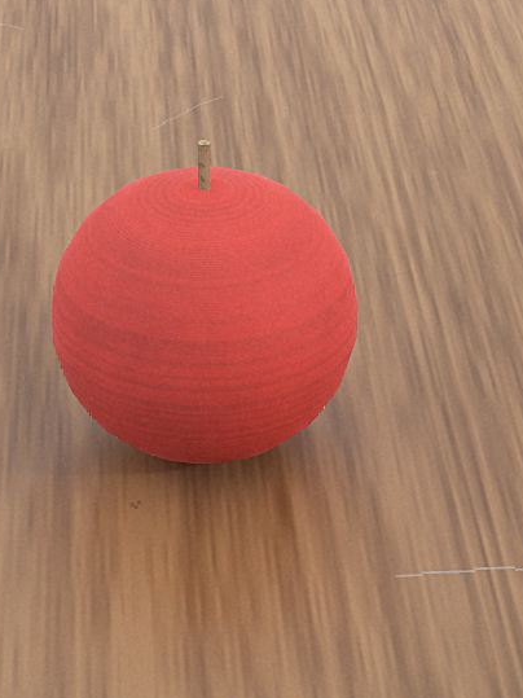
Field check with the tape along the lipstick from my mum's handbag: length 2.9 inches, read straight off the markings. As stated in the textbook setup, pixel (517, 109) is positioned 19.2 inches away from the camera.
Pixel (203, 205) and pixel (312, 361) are 1.1 inches apart.
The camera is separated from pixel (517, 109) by 19.2 inches.
